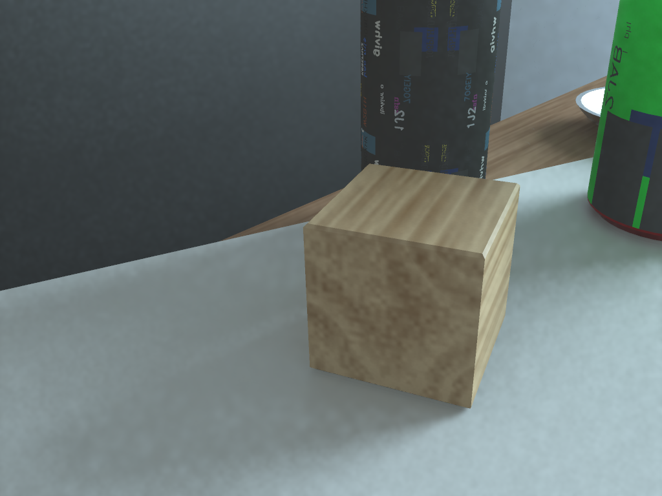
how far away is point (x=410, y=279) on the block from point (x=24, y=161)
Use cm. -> 46.6 cm
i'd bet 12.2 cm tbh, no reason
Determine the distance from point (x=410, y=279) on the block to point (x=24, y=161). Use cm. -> 46.6 cm
